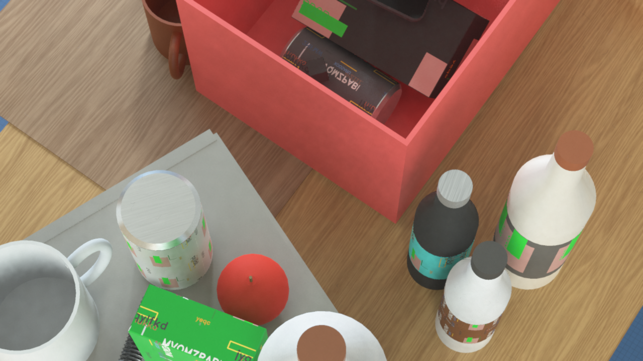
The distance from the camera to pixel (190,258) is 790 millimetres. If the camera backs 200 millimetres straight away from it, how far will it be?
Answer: 990 millimetres.
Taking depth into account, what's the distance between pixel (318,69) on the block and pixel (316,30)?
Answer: 39 millimetres.
